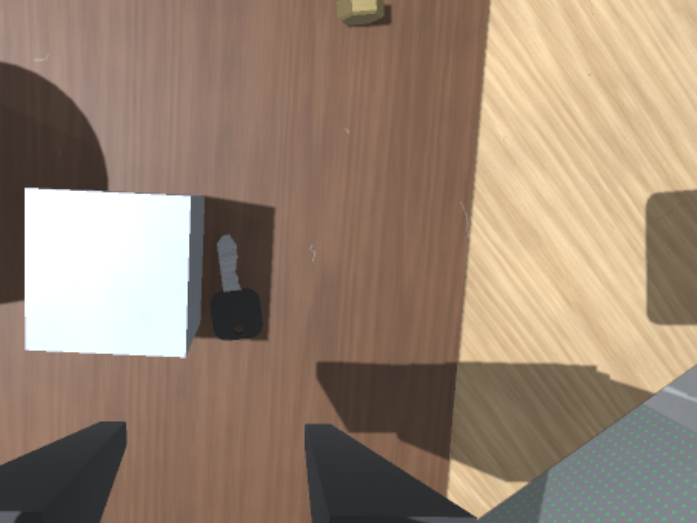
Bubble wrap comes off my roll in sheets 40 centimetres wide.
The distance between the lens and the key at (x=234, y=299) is 24 centimetres.
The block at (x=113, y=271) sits 18 centimetres from the camera.
